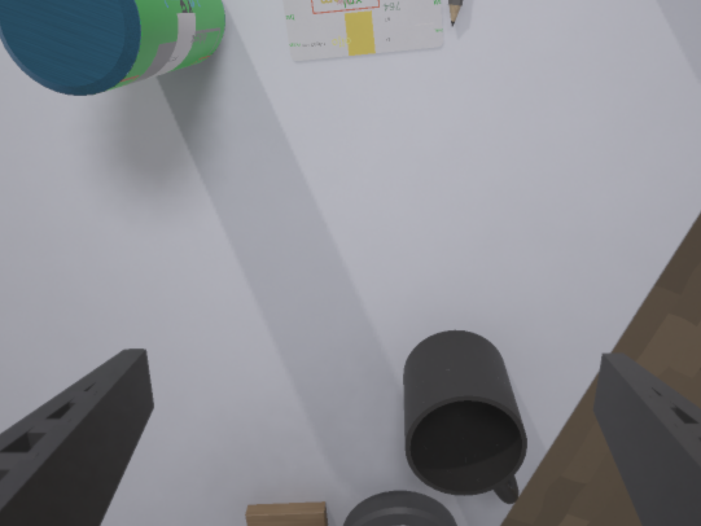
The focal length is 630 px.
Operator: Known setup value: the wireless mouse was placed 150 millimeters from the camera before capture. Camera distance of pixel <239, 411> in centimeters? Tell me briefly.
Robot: The depth of pixel <239, 411> is 45.4 centimetres.
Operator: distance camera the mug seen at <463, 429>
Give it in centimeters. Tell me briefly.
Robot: The distance from the camera to the mug seen at <463, 429> is 42.7 centimetres.
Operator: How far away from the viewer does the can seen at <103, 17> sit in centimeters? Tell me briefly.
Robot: The range from the camera to the can seen at <103, 17> is 23 centimetres.
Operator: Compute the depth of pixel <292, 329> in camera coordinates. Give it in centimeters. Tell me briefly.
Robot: Pixel <292, 329> is at a depth of 42.6 centimetres.
